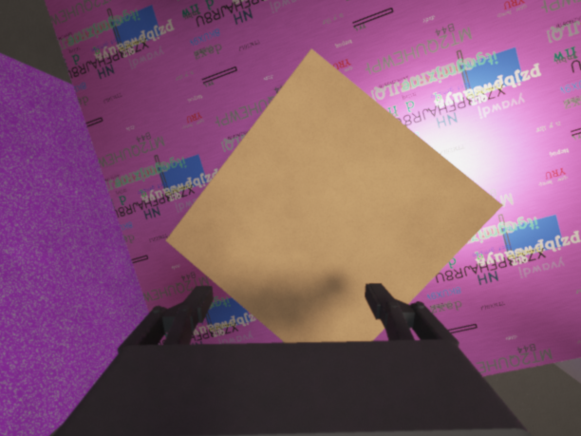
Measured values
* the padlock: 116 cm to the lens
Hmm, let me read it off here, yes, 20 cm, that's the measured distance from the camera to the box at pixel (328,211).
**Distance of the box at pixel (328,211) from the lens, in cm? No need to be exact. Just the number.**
20

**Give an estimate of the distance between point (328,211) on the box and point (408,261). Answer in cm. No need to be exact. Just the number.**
7

